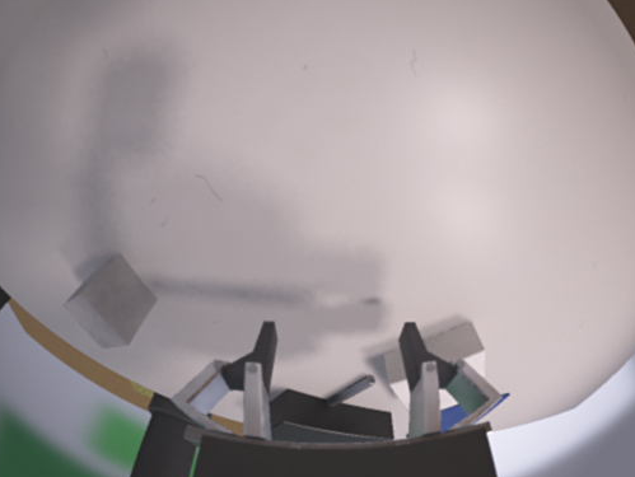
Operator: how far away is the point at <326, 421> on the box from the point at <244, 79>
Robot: 0.248 metres
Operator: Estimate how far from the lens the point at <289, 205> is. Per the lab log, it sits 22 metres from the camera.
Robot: It looks closer to 0.115 metres, so I'd double-check that 22 metres.
